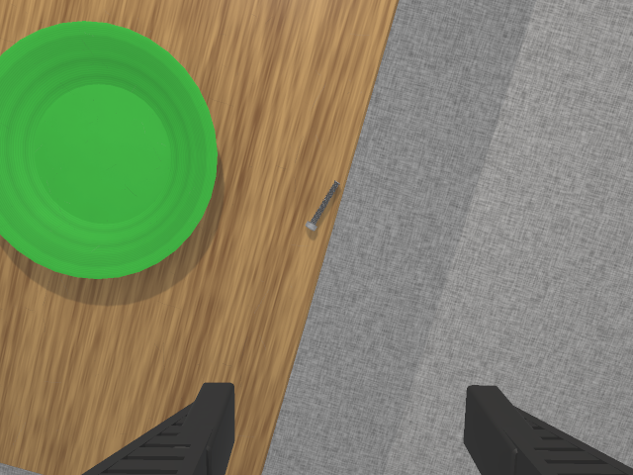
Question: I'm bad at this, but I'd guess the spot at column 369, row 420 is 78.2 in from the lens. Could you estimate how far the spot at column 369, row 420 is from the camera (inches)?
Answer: 45.8

